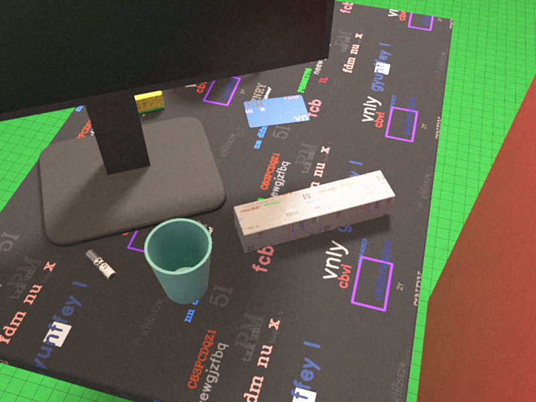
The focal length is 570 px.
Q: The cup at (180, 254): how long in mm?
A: 90
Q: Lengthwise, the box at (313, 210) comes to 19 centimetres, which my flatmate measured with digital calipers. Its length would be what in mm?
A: 190
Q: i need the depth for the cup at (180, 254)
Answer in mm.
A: 632
